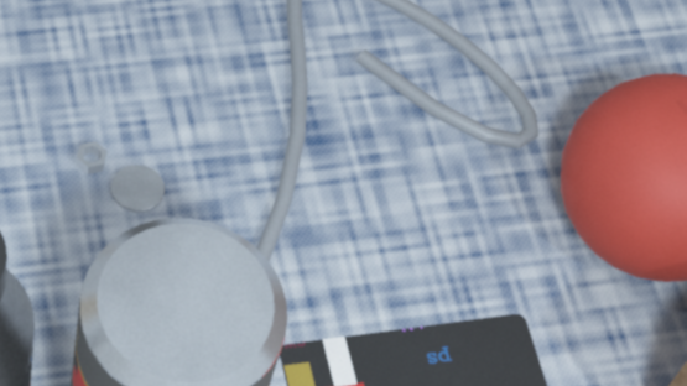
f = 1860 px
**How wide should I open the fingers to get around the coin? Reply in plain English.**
In reality, the coin is 0.018 metres wide.

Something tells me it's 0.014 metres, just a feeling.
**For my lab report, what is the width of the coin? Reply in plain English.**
In reality, the coin is 0.018 metres wide.

